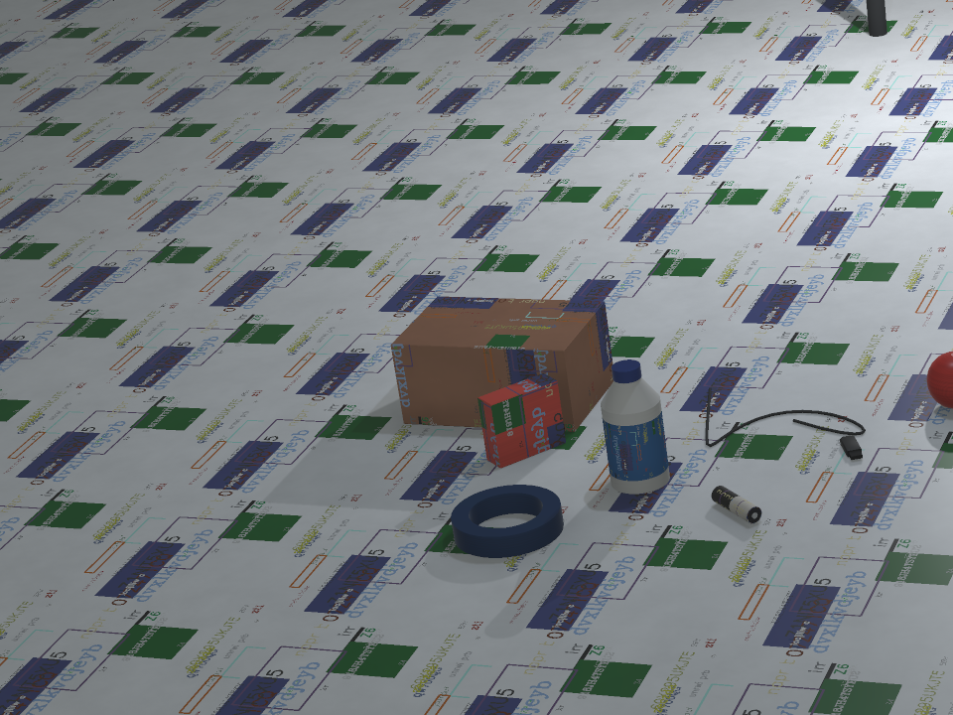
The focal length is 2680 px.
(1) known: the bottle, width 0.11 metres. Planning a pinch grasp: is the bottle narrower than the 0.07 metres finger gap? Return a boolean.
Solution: False
